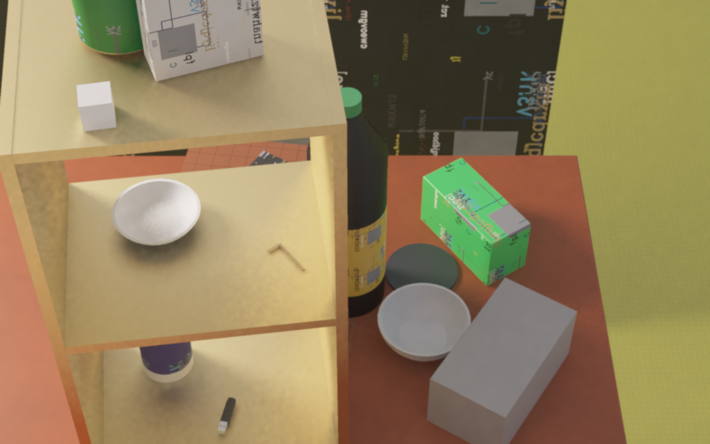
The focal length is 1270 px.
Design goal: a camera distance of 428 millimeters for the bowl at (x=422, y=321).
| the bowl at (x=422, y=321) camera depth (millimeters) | 1502 |
